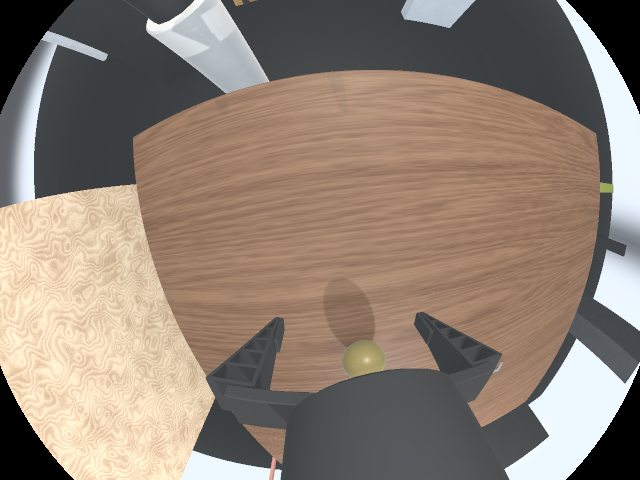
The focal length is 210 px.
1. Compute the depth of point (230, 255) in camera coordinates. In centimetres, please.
18.1 cm
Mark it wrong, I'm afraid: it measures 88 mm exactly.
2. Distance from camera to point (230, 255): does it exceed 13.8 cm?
No
